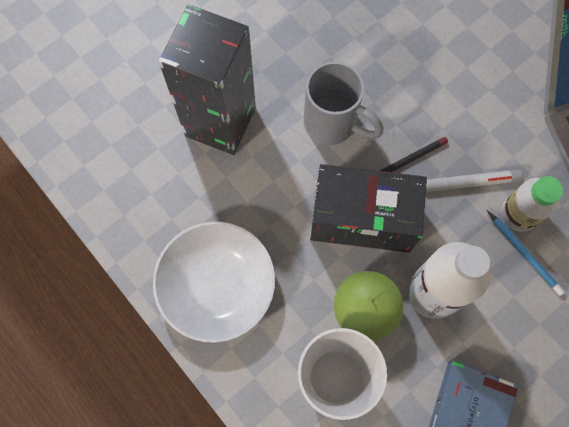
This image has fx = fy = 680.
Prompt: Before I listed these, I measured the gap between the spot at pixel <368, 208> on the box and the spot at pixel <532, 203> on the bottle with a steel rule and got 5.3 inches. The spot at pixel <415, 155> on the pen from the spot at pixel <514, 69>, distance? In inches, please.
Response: Approximately 5.3 inches

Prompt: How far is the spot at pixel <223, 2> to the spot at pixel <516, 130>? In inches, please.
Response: Approximately 12.1 inches

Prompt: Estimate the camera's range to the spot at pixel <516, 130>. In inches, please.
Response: Approximately 25.1 inches

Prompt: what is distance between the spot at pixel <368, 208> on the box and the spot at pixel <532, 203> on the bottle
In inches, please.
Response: 5.3 inches

